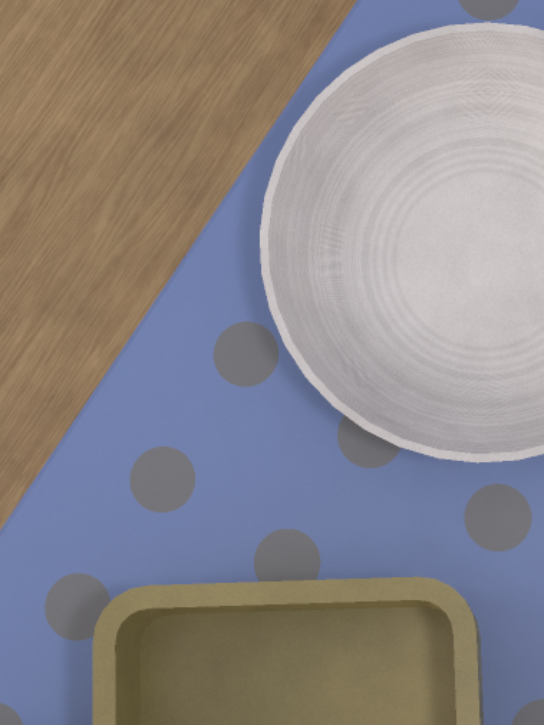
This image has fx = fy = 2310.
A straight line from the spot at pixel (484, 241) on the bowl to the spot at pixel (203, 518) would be 14.4cm long.
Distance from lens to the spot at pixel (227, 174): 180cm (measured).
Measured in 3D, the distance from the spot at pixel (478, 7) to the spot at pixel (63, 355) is 95.8cm.
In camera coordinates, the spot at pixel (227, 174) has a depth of 180cm.
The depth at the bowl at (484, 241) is 85.7cm.
